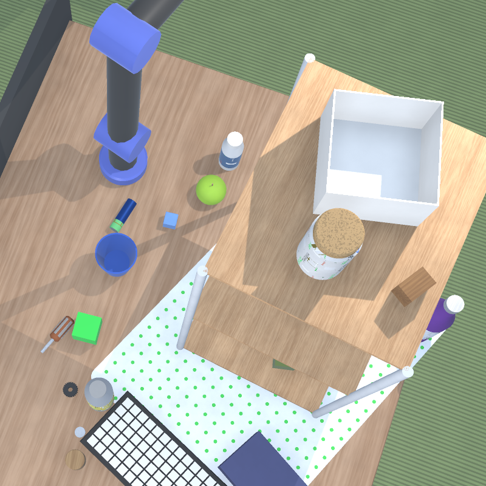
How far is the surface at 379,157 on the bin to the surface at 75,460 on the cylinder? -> about 2.7 ft
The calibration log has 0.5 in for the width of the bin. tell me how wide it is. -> That 0.5 in doesn't fit this picture. I'd estimate 0.5 ft.
